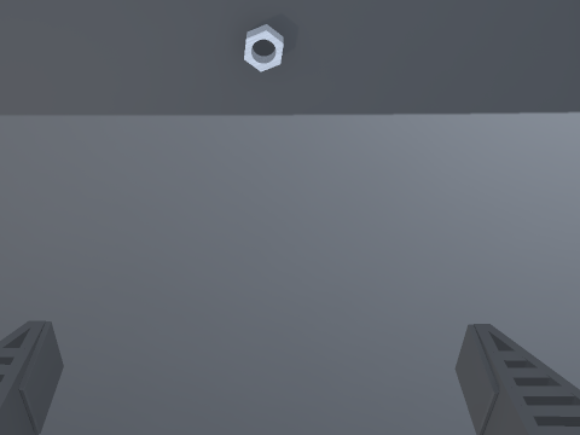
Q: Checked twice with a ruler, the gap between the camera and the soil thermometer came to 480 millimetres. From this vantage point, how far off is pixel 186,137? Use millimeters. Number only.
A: 347
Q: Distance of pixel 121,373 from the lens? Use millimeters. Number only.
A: 472
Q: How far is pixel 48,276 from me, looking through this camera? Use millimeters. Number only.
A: 409
